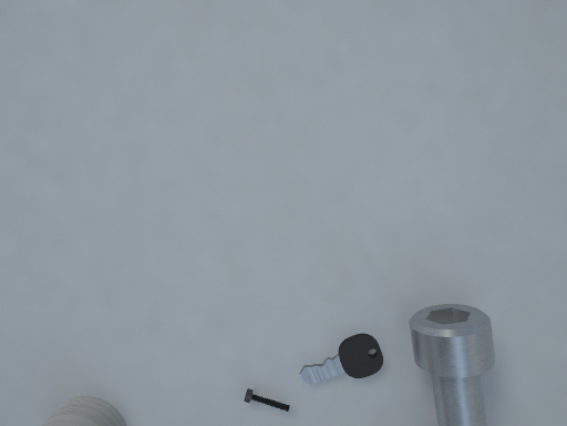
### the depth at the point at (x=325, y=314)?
The camera is 19.2 cm from the point at (x=325, y=314).

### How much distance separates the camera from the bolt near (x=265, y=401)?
I'd estimate 19.4 cm.

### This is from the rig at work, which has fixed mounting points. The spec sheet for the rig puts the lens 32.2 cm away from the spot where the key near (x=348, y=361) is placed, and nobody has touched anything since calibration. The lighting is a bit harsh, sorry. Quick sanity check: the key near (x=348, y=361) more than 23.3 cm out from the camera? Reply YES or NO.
YES.

